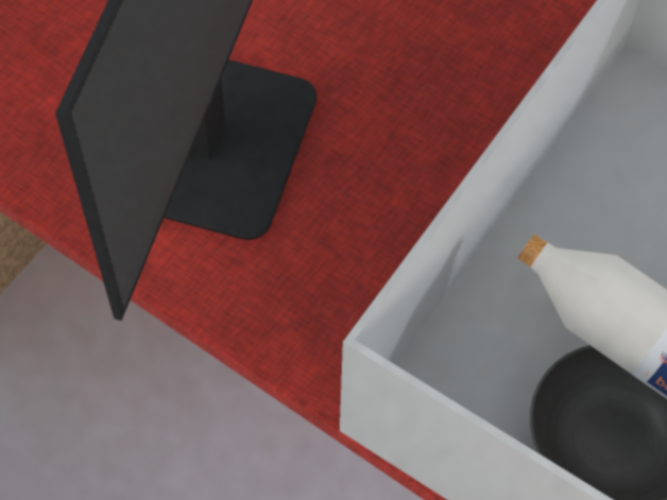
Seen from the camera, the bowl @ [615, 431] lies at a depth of 5 feet.
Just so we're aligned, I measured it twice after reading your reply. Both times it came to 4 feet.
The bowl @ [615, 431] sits 4 feet from the camera.
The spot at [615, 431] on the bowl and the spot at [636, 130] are 1 foot apart.
